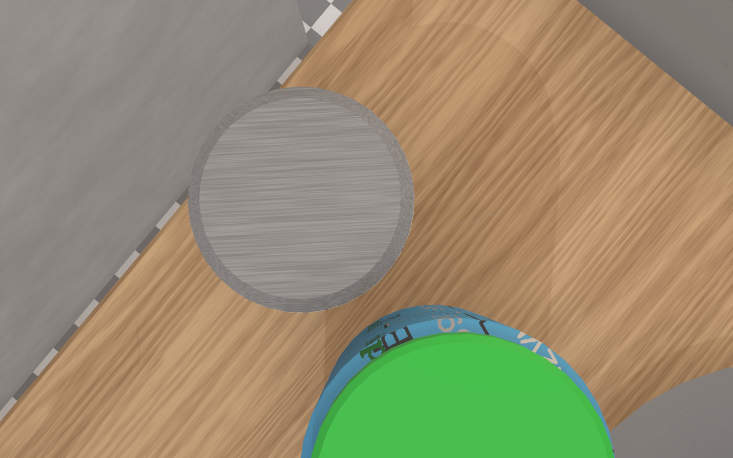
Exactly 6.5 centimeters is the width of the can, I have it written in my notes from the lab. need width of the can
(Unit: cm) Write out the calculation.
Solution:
Actual size ≈ 6.5 cm (from the question)
So the width is 6.5 cm.
